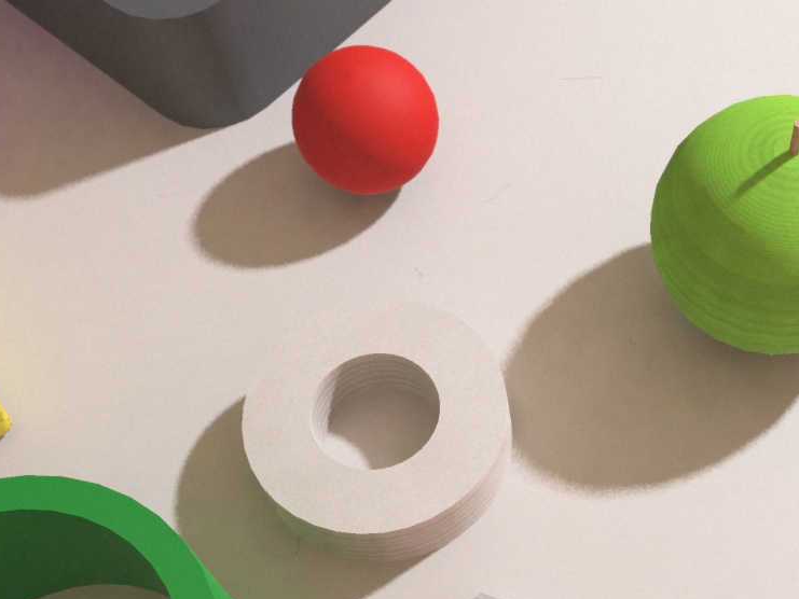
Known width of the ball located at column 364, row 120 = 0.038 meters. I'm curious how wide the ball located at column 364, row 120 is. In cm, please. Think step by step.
True size ≈ 3.8 cm (your figure)
Answer: 3.8 cm
